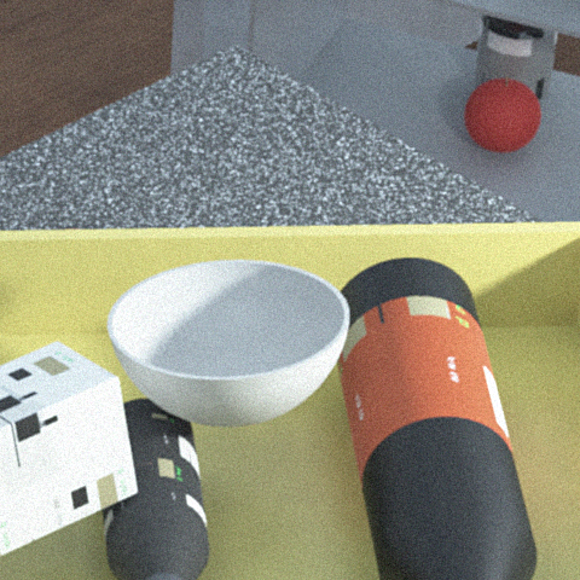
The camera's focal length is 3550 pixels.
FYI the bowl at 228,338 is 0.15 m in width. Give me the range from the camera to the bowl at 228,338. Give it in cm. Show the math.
Actual size = 15.0 cm (from the question)
Endpoints: (112, 343), (342, 343)
Size in the image = 342 - 112 = 230 px
Distance from the camera = focal length × actual size / size in the image = 3550 × 15.0 / 230 = 231.5 cm
